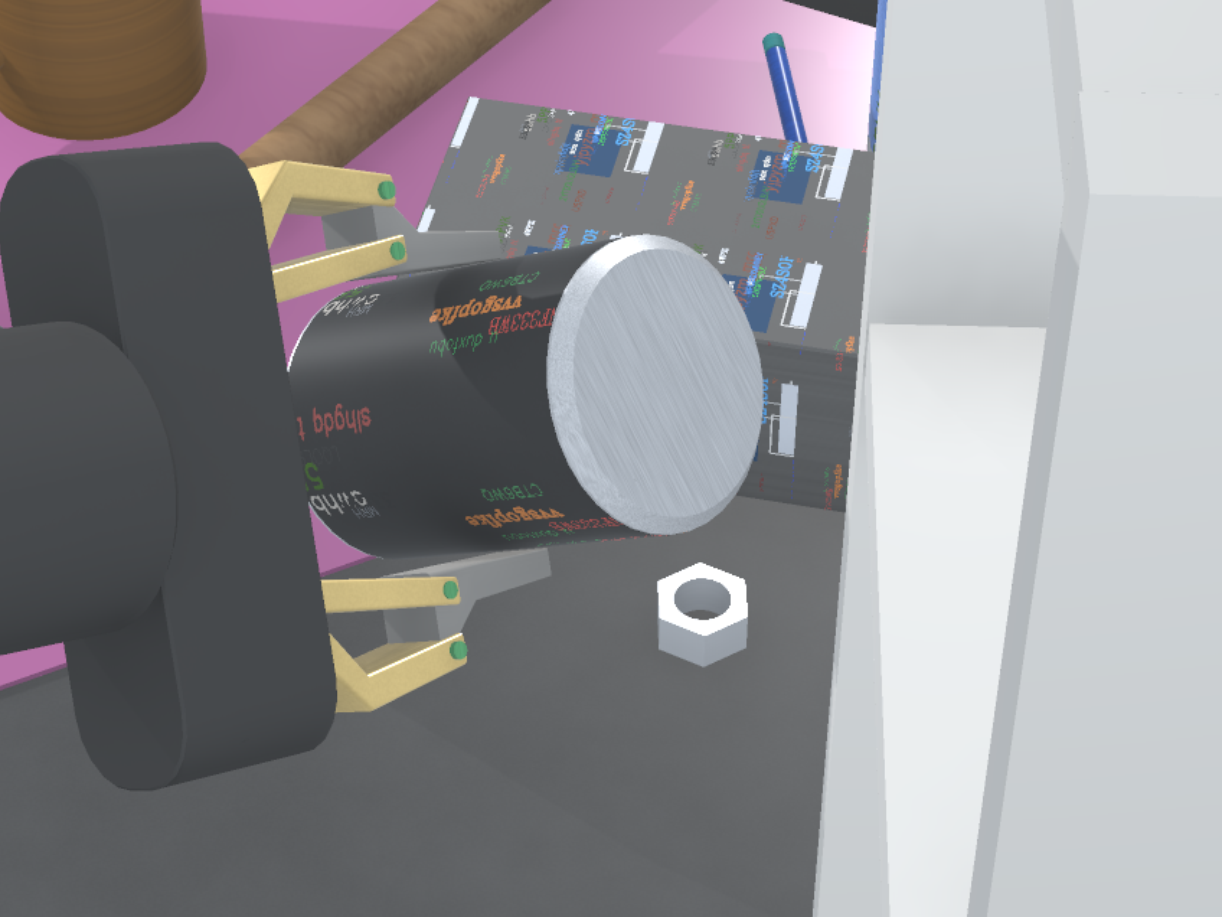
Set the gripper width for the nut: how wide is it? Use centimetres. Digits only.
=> 2.6
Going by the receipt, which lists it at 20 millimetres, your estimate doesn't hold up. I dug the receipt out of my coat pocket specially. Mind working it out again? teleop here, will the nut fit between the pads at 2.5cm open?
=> Yep.
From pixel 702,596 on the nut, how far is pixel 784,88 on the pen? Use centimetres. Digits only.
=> 18.5
